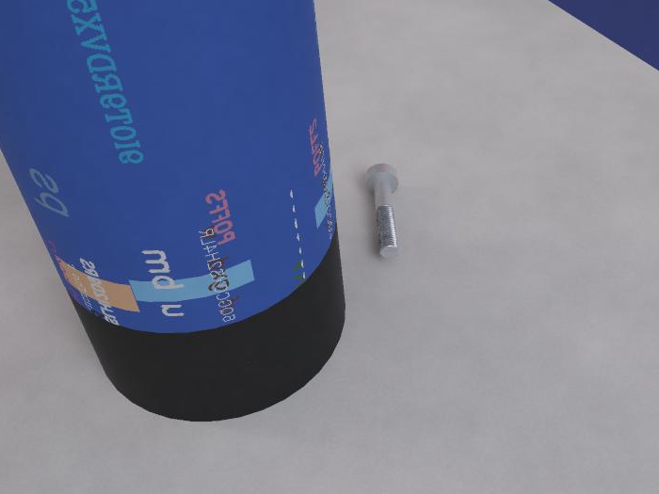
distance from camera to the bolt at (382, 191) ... 289 mm.
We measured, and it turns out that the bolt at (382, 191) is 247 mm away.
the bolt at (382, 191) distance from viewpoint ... 247 mm.
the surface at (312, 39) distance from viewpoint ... 162 mm.
